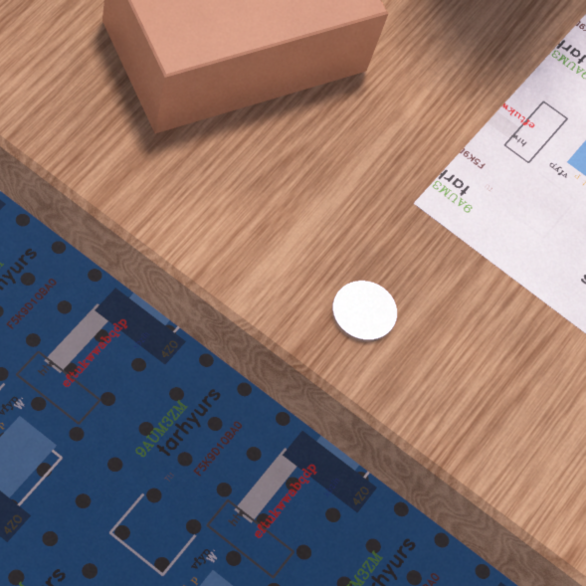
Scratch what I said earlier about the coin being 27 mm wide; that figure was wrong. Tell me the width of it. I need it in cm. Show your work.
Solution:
Depth ≈ 43.5 cm
Edge pixels: (335, 296), (393, 325)
Size in the image = √((393 − 335)² + (325 − 296)²) = 65 px
Focal length ≈ 1520 px
True size = depth × size in the image ÷ focal length = 43.5 × 65 ÷ 1520 = 1.9 cm
